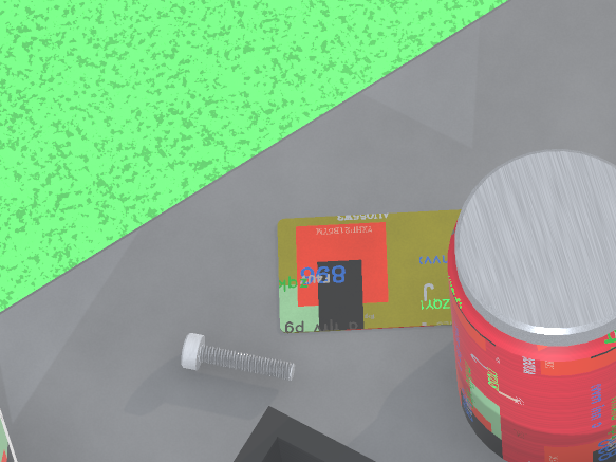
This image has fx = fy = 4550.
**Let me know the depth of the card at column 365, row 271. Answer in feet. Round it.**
~6 feet

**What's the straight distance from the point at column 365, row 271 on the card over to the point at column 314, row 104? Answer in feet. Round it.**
~3 feet

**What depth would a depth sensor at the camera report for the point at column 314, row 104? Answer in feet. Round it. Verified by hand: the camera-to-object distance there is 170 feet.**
That 170 feet doesn't fit this picture. I'd estimate 10 feet.

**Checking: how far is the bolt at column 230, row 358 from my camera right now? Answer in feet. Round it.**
~6 feet

